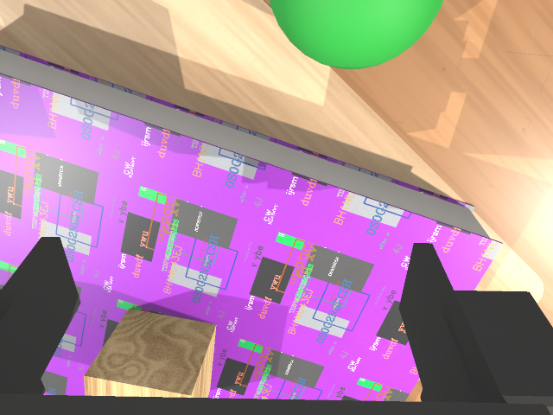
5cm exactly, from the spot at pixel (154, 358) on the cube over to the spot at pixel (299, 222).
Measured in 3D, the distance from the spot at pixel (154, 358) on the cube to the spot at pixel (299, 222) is 5cm.
